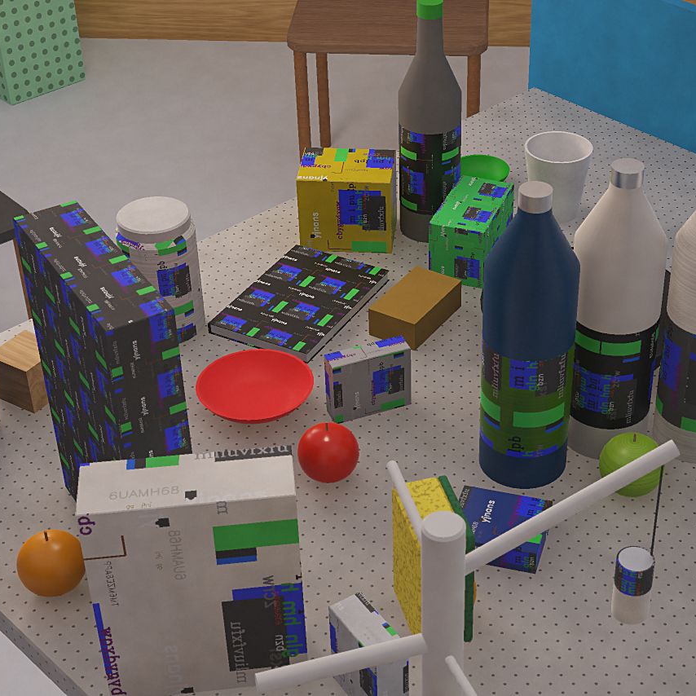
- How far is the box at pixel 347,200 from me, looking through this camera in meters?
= 1.71
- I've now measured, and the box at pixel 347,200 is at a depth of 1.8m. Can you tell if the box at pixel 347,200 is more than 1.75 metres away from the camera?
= Yes.
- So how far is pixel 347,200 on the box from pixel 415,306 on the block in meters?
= 0.21
